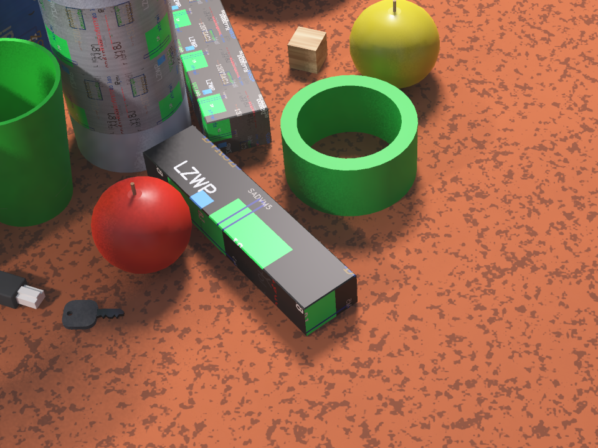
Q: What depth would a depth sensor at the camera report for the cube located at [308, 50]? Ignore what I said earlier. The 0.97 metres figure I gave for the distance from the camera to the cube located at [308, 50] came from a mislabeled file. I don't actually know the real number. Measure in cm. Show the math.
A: Real size ≈ 3.3 cm
Opposite edges: (288, 45), (327, 54)
Apparent size = √((327 − 288)² + (54 − 45)²) = 40 px
Focal length ≈ 1230 px
Distance = focal length × real size / apparent size = 1230 × 3.3 / 40 = 101.5 cm
